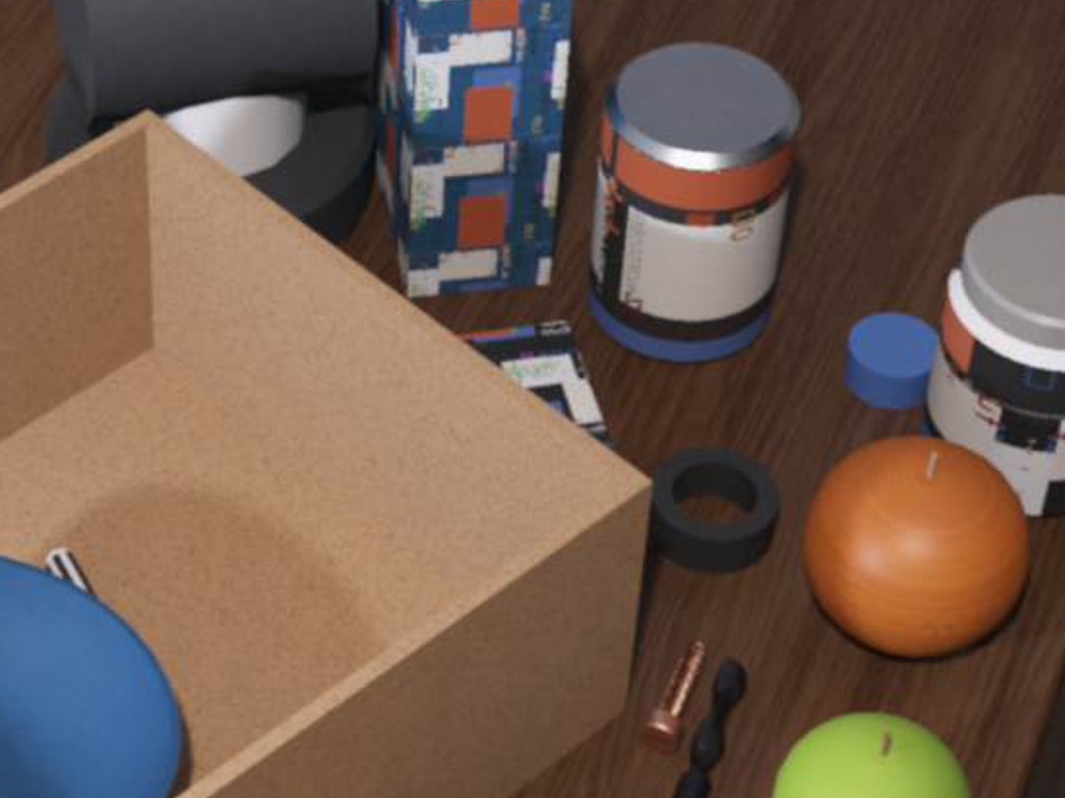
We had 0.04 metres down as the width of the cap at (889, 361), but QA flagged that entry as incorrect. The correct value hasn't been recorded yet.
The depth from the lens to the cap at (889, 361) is 1.28 metres.
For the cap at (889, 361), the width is 0.03 metres.
